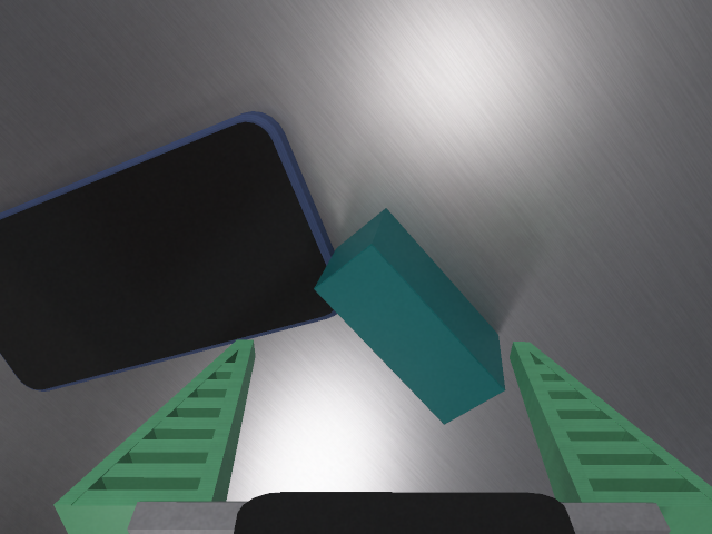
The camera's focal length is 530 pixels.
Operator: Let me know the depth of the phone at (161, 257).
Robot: 17.4 centimetres
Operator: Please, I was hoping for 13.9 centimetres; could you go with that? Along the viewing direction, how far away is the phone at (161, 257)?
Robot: 17.4 centimetres
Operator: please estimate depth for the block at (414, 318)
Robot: 14.2 centimetres
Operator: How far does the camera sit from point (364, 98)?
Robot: 15 centimetres
